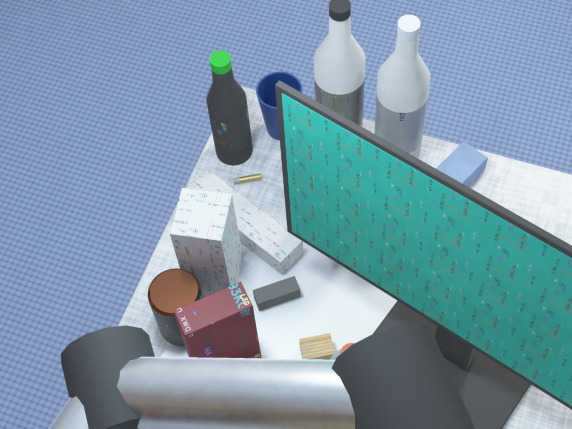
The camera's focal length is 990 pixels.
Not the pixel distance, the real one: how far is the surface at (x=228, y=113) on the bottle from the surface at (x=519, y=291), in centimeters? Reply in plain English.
The Euclidean distance from the surface at (x=228, y=113) on the bottle to the surface at (x=519, y=291) measures 55.4 cm.
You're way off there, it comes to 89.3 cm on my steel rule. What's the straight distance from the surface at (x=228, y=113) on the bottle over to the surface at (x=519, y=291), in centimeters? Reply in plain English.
The segment joining the surface at (x=228, y=113) on the bottle and the surface at (x=519, y=291) has a length of 89.3 cm.
